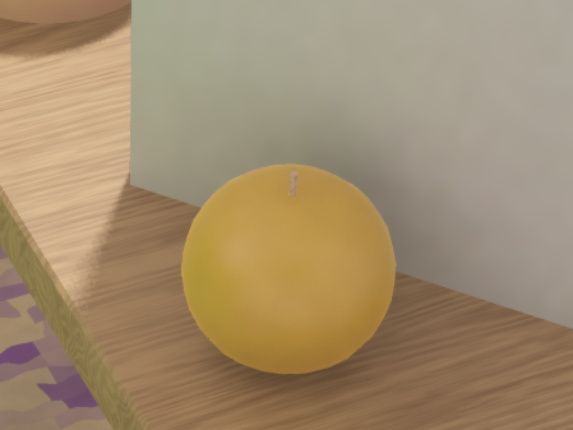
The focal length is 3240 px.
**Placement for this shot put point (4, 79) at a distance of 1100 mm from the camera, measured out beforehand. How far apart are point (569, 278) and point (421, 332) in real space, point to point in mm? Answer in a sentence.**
It comes to 49 mm.

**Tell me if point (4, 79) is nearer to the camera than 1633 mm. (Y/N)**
Y

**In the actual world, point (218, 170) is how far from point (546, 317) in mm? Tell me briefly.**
115 mm

